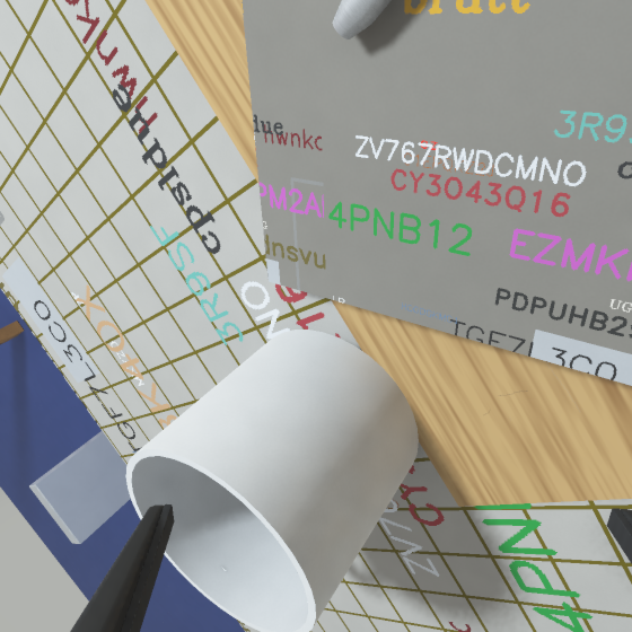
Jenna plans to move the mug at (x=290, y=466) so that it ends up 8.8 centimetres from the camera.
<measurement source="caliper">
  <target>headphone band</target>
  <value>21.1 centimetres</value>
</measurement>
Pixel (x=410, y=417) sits 22.3 centimetres from the camera.
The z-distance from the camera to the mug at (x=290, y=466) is 17.8 centimetres.
